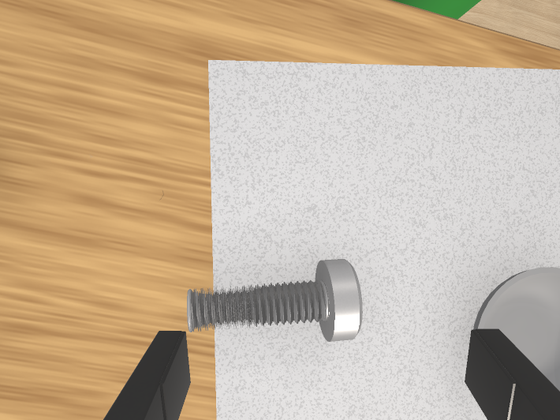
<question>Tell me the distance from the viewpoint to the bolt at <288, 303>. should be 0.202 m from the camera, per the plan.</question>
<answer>about 0.184 m</answer>
